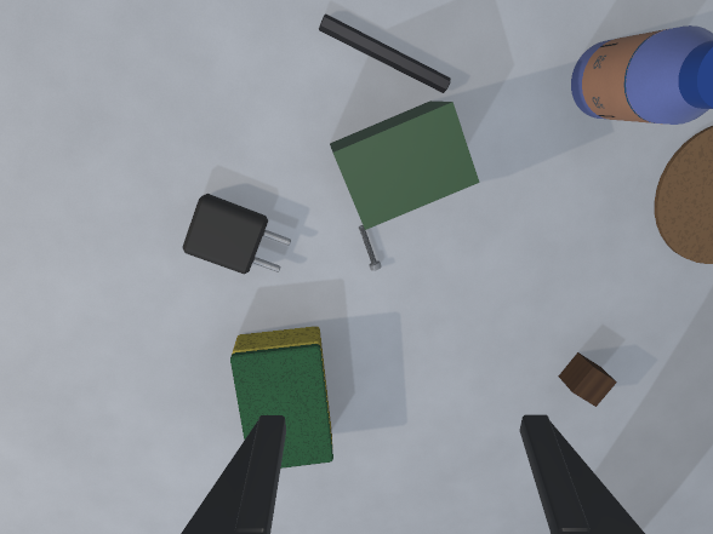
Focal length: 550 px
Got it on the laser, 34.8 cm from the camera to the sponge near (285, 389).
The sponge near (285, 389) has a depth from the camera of 34.8 cm.
